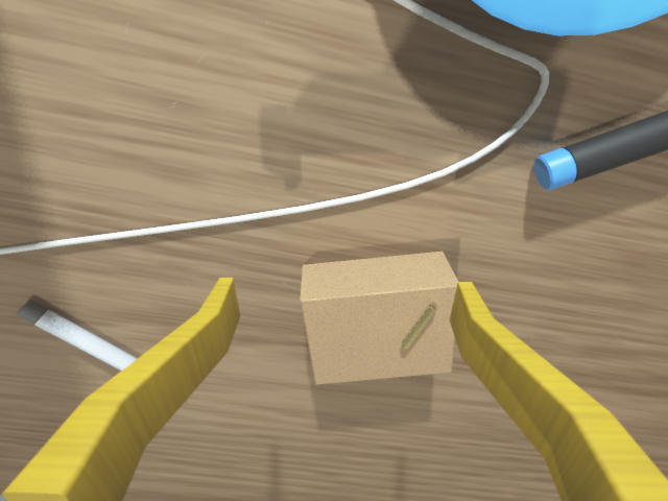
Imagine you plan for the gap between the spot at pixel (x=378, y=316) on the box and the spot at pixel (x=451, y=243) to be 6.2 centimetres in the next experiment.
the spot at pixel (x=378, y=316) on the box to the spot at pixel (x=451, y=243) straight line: 6.5 centimetres
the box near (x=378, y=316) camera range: 21.2 centimetres
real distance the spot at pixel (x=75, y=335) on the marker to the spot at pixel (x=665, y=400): 45.5 centimetres
